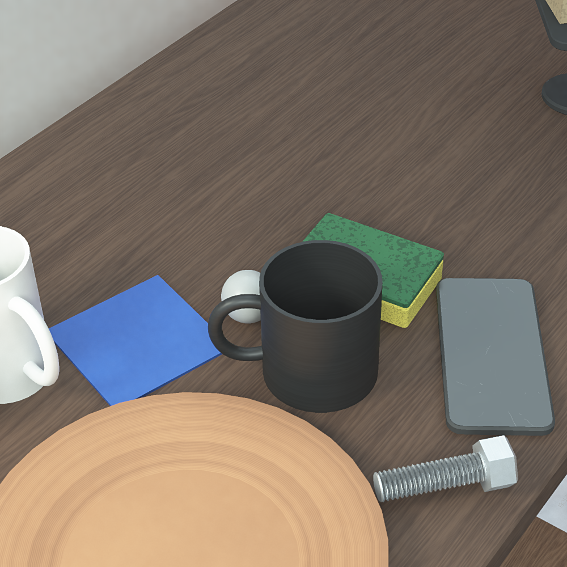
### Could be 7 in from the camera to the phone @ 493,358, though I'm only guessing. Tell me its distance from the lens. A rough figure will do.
Somewhere near 35 in.

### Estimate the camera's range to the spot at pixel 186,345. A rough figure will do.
About 36 in.

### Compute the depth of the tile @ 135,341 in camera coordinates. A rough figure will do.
It's 36 in away.

